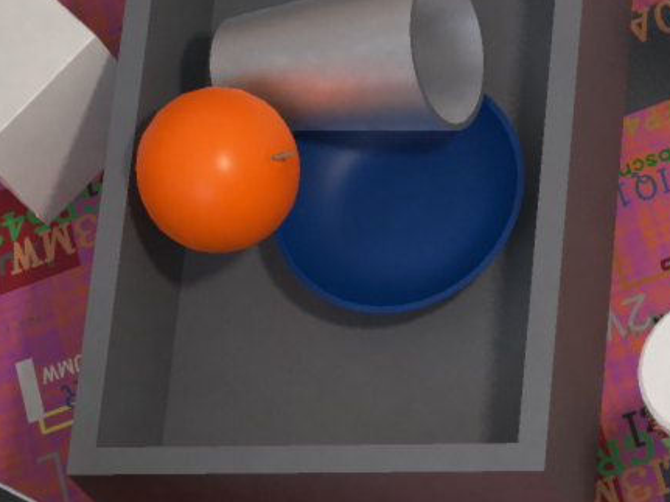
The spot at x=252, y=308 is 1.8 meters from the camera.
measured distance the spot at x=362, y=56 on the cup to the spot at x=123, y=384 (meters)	0.16
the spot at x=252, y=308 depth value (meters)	1.8
